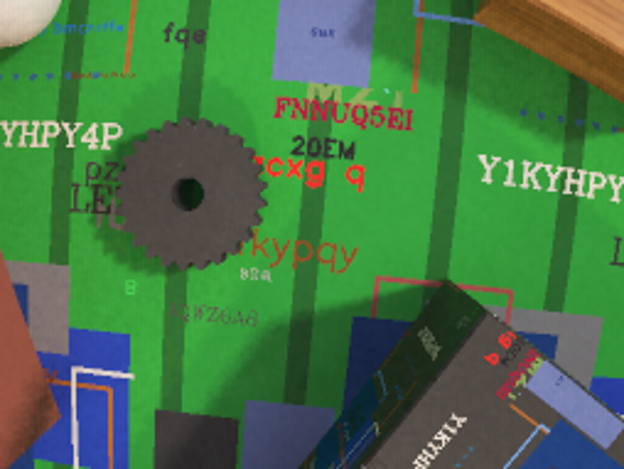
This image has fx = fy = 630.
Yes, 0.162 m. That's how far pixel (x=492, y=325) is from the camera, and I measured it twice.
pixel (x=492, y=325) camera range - 0.162 m
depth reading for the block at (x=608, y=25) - 0.169 m
